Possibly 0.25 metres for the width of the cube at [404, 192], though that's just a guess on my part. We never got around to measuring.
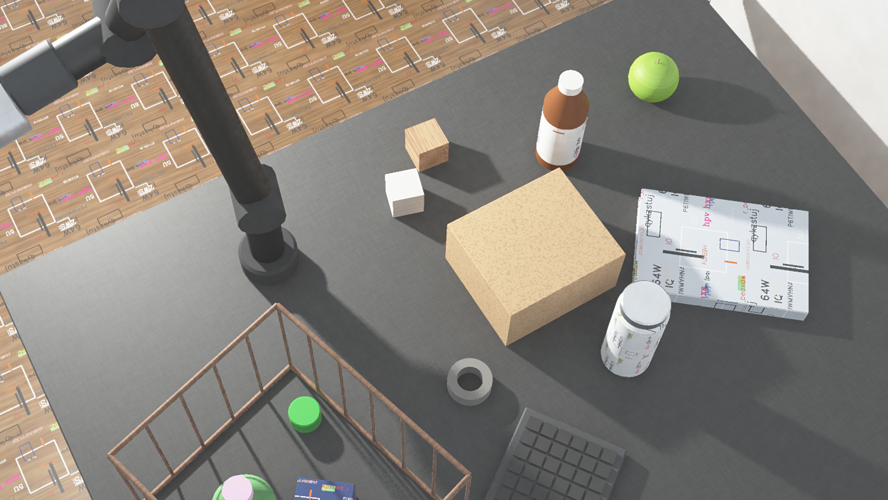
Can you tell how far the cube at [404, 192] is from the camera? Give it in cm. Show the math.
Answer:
Actual span ≈ 4.6 cm
Edges: (387, 196), (421, 189)
Span in pixels = √((421 − 387)² + (196 − 189)²) = 35 px
Focal length ≈ 1190 px
Distance = focal length × actual span ÷ span in pixels = 1190 × 4.6 ÷ 35 = 156.4 cm
